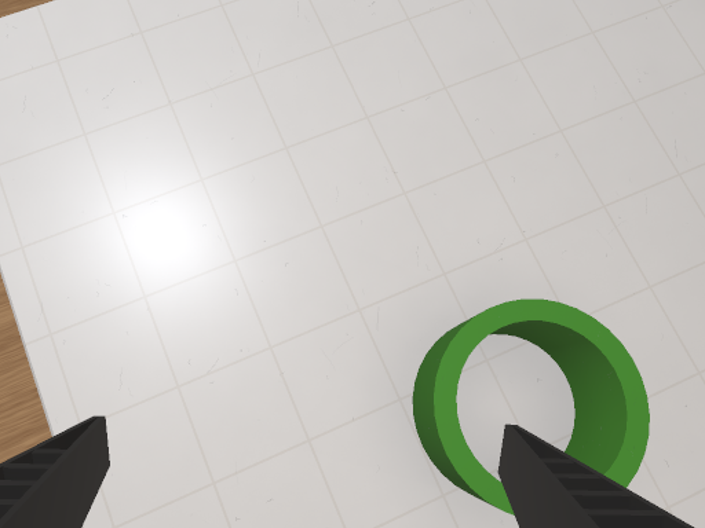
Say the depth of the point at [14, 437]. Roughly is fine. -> About 103 centimetres.
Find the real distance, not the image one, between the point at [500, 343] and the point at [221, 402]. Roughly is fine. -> About 15 centimetres.
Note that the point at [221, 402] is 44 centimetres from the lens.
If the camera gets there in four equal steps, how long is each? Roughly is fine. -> 11 centimetres.
